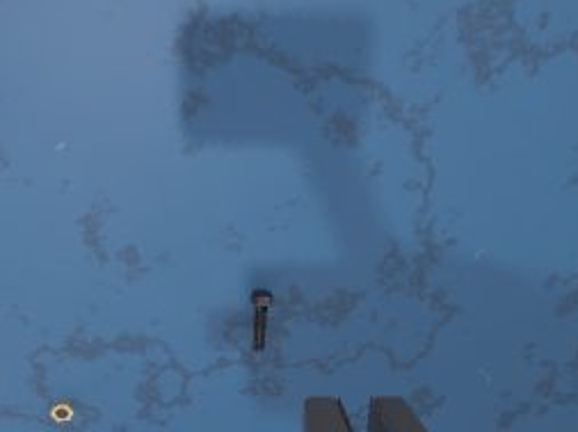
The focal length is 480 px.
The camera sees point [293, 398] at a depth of 0.255 meters.
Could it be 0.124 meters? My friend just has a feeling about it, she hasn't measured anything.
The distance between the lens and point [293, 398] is 0.255 meters.
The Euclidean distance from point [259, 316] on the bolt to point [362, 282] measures 0.053 meters.
